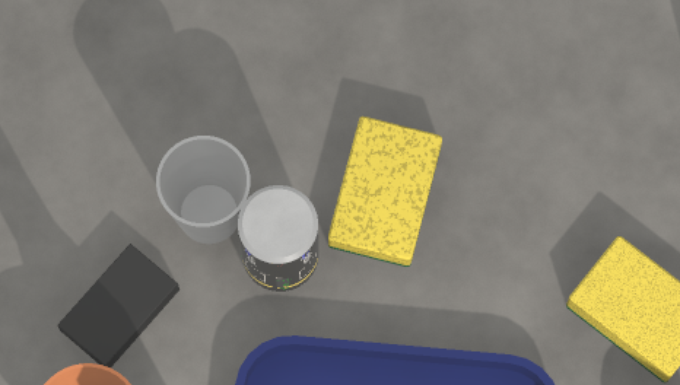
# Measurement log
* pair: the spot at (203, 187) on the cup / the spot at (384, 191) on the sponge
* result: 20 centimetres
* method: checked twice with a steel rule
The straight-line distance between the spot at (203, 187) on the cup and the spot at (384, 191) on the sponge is 20 centimetres.
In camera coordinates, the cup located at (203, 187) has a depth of 288 centimetres.
